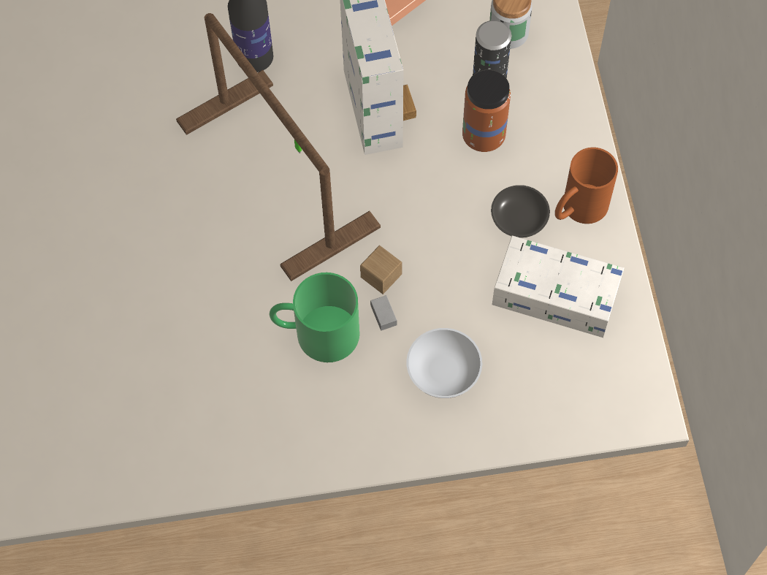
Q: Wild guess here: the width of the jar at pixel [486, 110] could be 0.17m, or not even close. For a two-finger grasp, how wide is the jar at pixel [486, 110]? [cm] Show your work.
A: Depth ≈ 232.8 cm
Edge pixels: (464, 108), (507, 113)
Size in the image = sqrt((507 - 464)^2 + (113 - 108)^2) = 43 px
Focal length ≈ 1580 px
True size = depth * size in the image / focal length = 232.8 * 43 / 1580 = 6.3 cm
